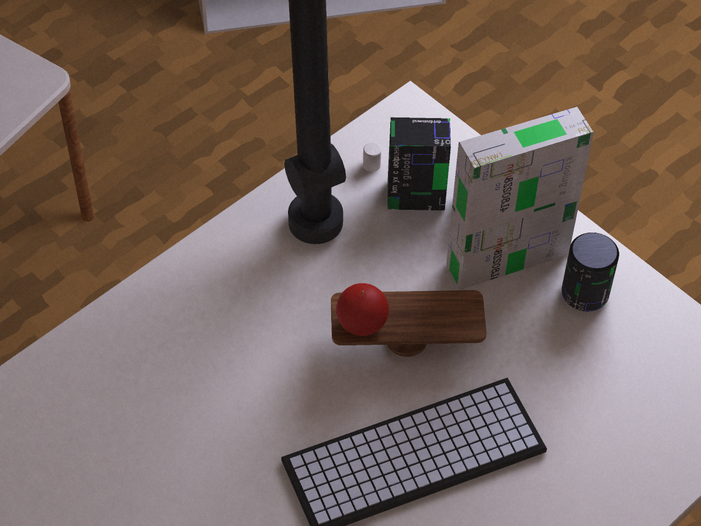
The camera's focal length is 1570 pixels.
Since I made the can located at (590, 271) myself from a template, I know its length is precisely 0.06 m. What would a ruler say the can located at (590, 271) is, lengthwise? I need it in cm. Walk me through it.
Actual size = 6.0 cm, as given
So the length is 6.0 cm.
